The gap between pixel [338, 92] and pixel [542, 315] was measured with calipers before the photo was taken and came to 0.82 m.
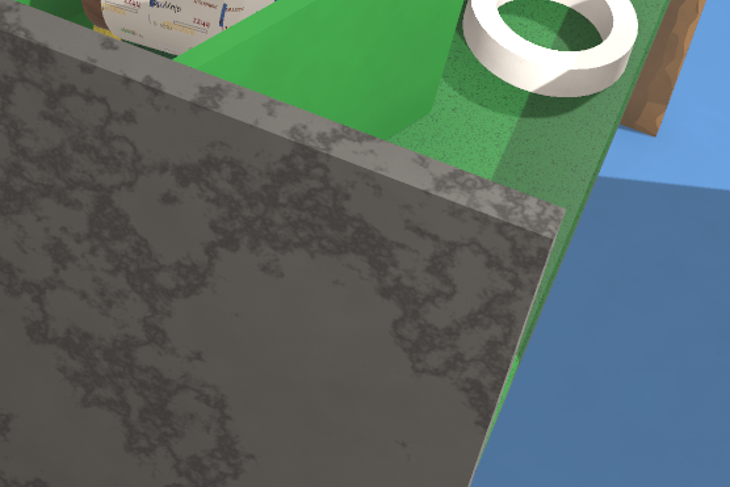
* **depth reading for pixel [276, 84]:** 1.41 m
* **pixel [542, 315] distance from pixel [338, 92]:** 0.82 m
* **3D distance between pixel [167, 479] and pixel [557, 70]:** 0.45 m
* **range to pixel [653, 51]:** 2.36 m
